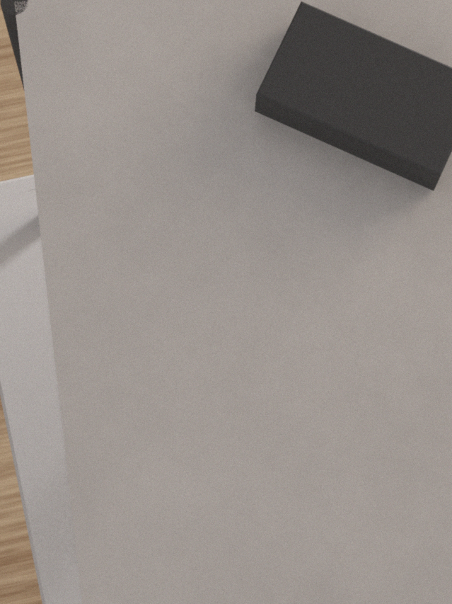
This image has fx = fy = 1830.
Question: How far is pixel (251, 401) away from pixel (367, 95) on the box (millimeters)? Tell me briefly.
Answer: Just about 135 mm.

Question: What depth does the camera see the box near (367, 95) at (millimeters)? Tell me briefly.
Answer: Roughly 757 mm from the viewpoint.

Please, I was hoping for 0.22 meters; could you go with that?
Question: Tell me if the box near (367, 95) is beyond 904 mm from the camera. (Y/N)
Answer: N.

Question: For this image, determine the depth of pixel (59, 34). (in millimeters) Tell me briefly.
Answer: 786 mm or so.

